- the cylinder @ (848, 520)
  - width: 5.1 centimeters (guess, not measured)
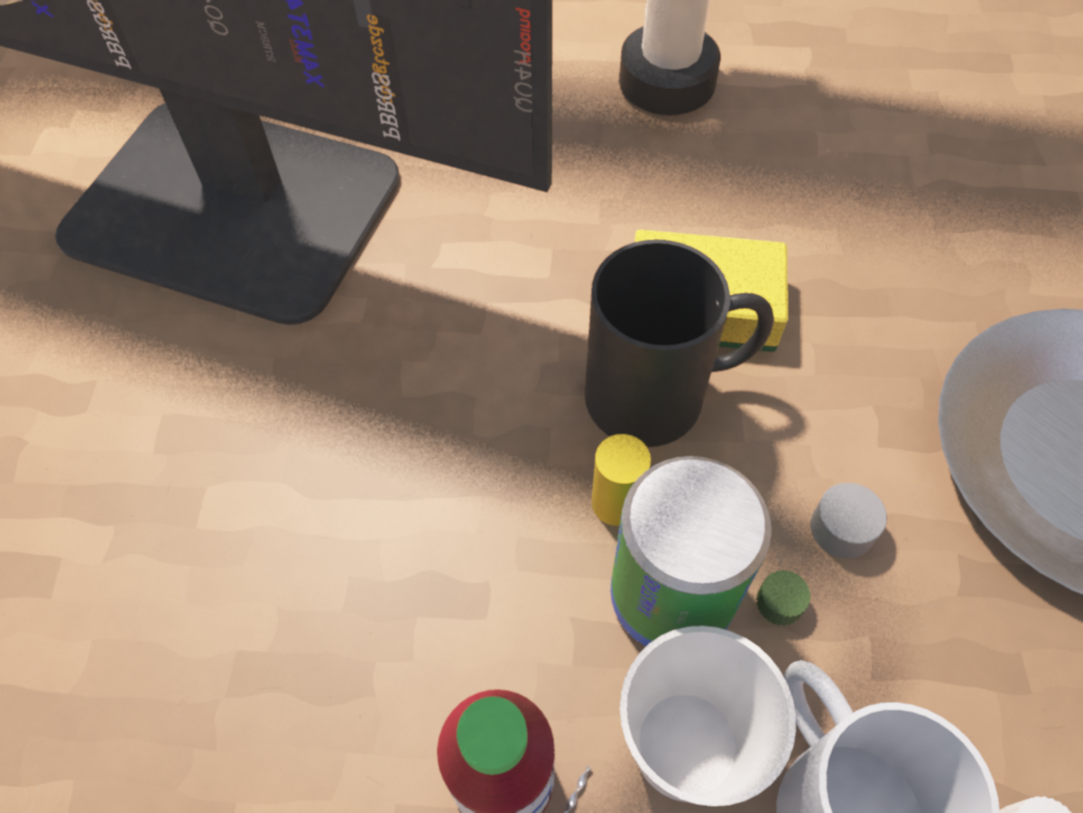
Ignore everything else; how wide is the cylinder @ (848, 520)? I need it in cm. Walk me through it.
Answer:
Distance: about 55.5 cm
Edges: (820, 501), (877, 539)
Apparent span = sqrt((877 - 820)^2 + (539 - 501)^2) = 69 px
Focal length: about 940 px
True span = distance * apparent span / focal length = 55.5 * 69 / 940 = 4.1 cm
